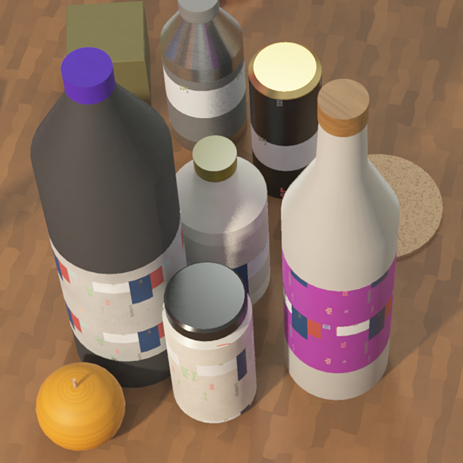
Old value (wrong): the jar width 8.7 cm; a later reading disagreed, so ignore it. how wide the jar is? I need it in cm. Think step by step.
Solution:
Distance from the camera ≈ 110.4 cm
Edges: (167, 348), (253, 335)
Apparent size = √((253 - 167)² + (348 - 335)²) = 87 px
Focal length ≈ 1640 px
Real size = distance from the camera × apparent size / focal length = 110.4 × 87 / 1640 = 5.9 cm
